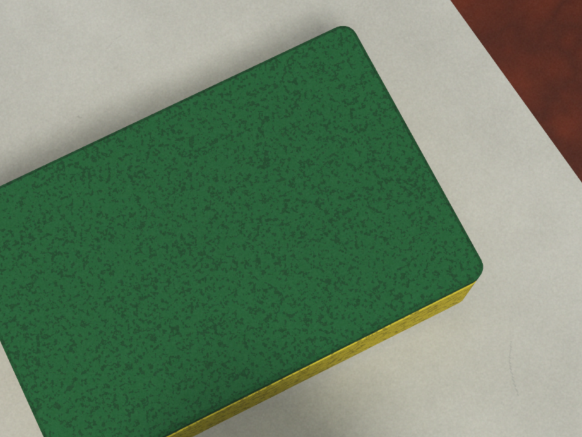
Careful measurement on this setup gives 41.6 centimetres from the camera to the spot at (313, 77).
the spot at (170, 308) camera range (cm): 39.8
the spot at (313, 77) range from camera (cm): 41.6
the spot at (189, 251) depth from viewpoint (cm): 40.2
